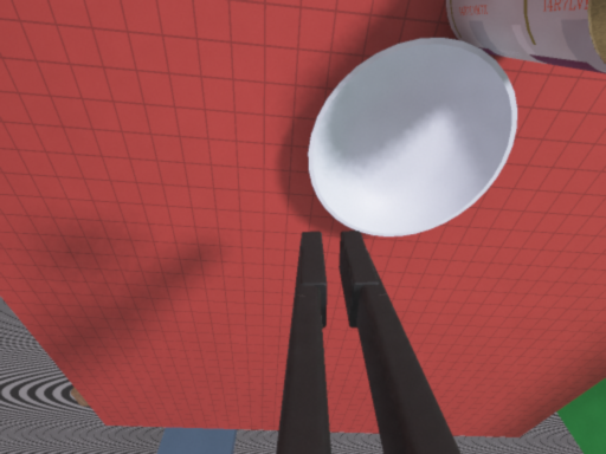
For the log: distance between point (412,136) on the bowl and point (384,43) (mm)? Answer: 65 millimeters
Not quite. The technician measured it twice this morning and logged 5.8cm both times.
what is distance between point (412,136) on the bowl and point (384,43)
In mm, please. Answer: 58 millimeters
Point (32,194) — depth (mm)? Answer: 214 millimeters
